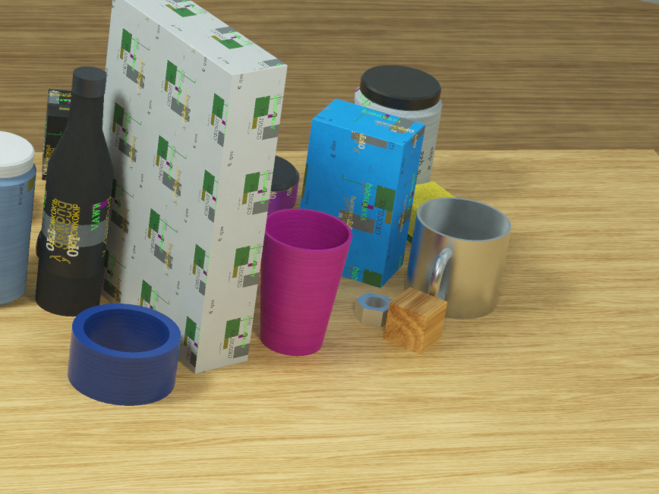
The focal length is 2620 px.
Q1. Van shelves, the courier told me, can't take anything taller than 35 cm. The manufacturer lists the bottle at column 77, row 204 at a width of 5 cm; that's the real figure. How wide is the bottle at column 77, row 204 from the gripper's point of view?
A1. 5 cm

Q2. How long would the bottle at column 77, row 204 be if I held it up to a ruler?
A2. 20 cm

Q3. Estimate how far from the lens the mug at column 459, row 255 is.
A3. 210 cm

